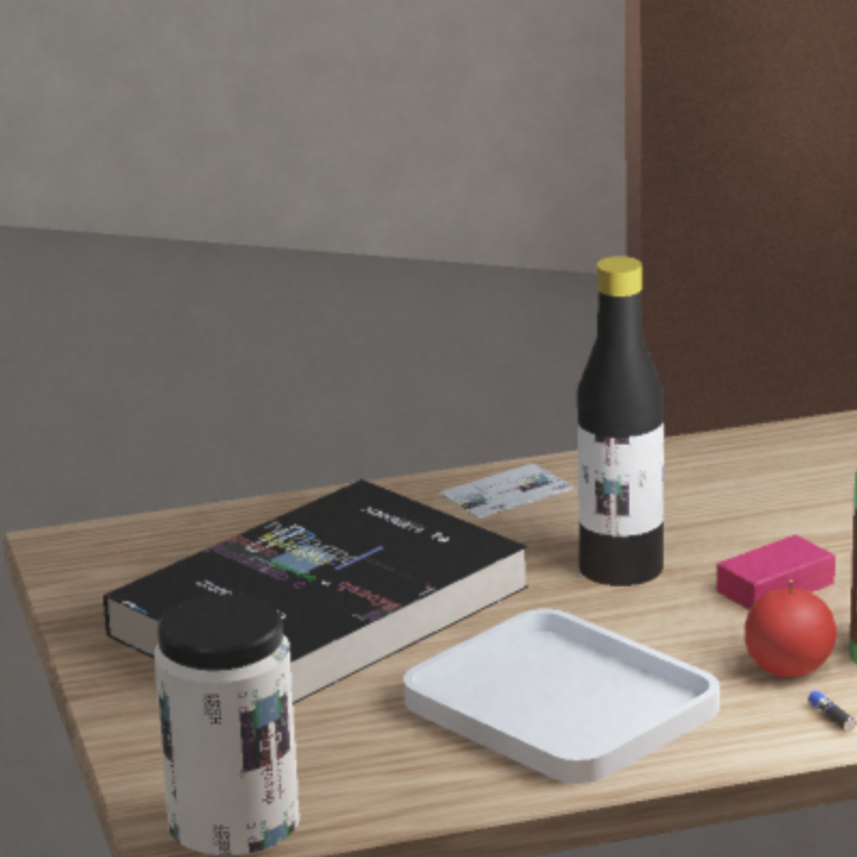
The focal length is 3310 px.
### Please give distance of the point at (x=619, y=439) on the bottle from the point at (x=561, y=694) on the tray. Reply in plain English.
The vector from the point at (x=619, y=439) on the bottle to the point at (x=561, y=694) on the tray has a length of 0.2 m.

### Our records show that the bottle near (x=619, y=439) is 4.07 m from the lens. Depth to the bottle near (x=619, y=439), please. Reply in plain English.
The depth at the bottle near (x=619, y=439) is 4.07 m.

